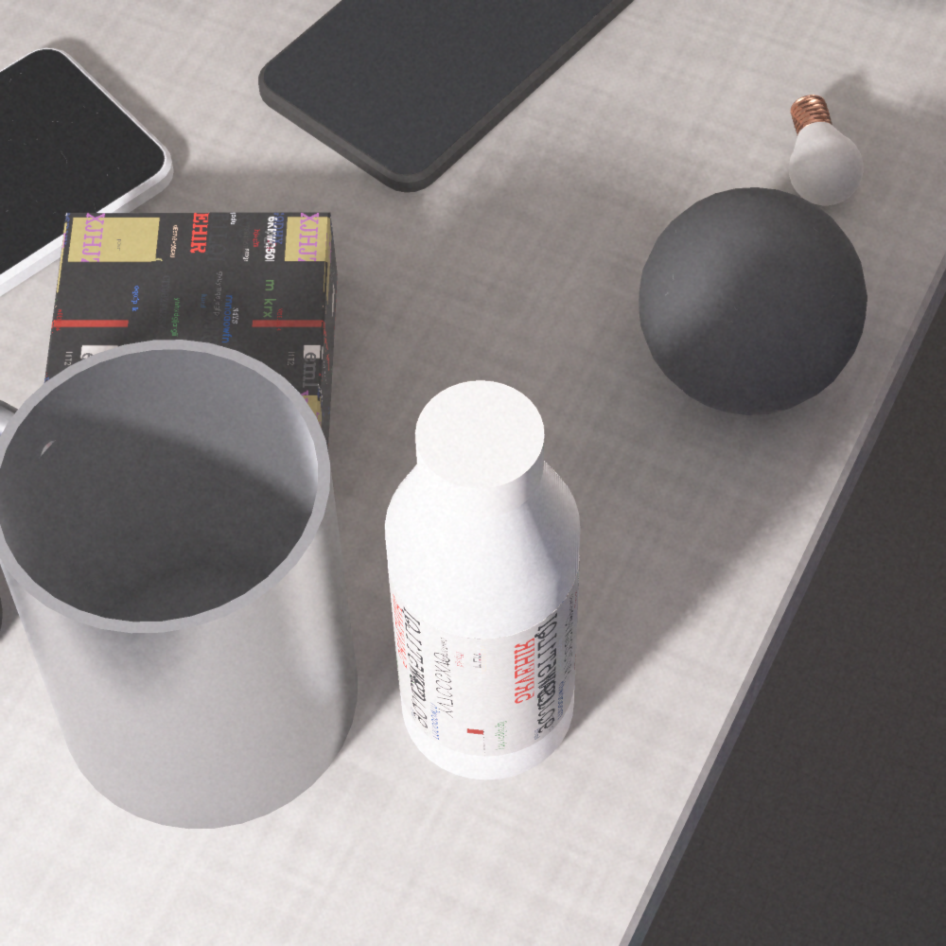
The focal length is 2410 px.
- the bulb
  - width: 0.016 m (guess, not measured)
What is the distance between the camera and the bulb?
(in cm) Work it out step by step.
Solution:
Actual span ≈ 2.0 cm
Opposite edges: (794, 149), (858, 149)
Apparent span = 858 - 794 = 64 px
Distance = focal length × actual span / apparent span = 2410 × 2.0 / 64 = 75.3 cm
